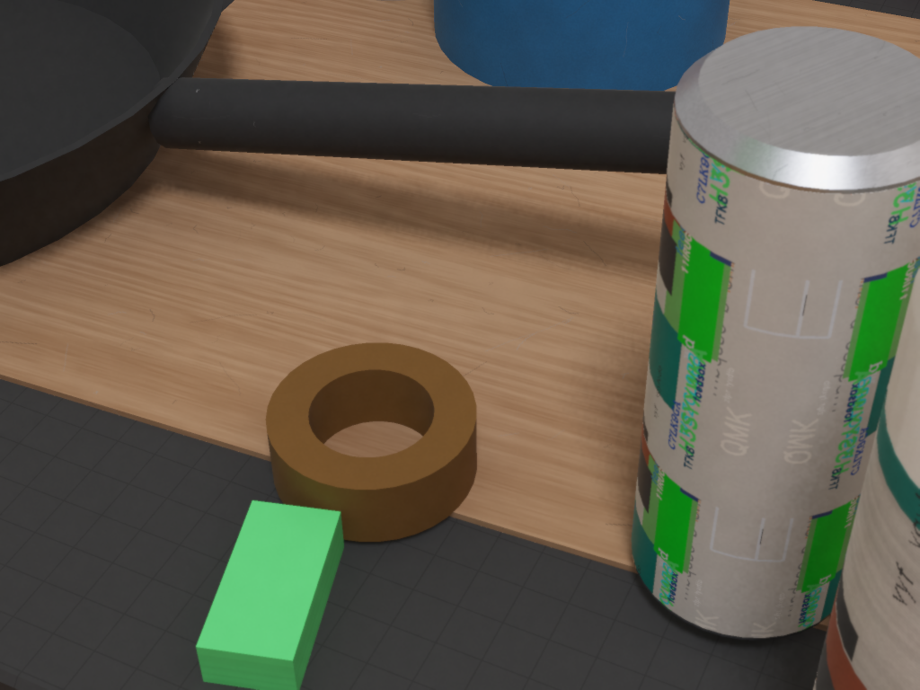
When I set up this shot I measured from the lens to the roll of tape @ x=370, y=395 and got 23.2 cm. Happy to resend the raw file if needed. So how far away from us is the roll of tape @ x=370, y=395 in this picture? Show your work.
Depth ≈ 23.2 cm (from the question)
There's nothing to calculate: the depth is 23.2 cm.
